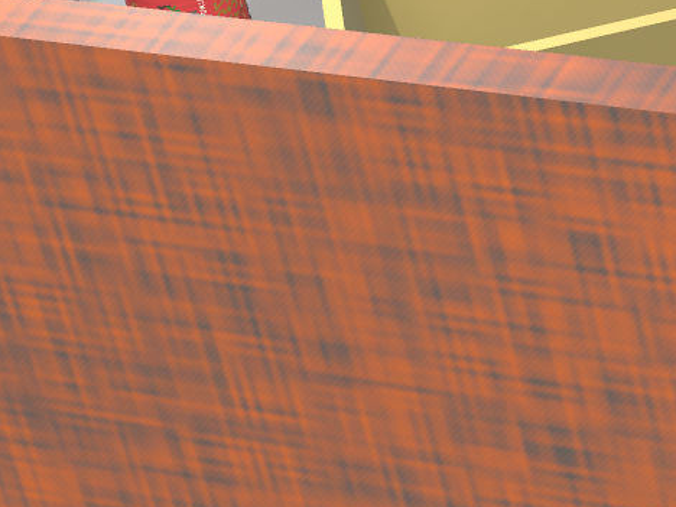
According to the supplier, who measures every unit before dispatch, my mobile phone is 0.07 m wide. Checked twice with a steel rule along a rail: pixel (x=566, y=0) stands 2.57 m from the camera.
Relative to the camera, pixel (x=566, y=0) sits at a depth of 2.57 m.
